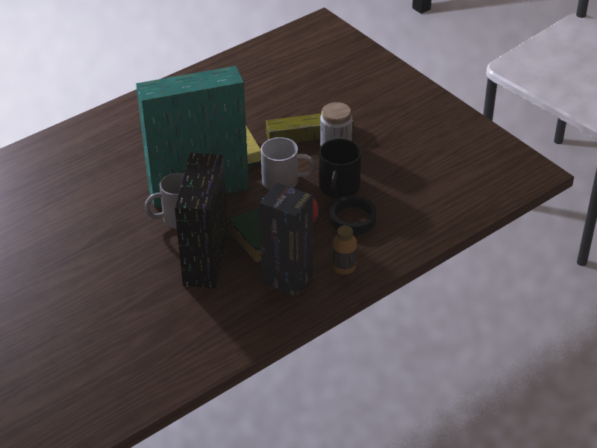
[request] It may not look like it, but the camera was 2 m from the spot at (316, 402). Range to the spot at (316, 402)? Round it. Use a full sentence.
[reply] The spot at (316, 402) sits 2 m from the camera.
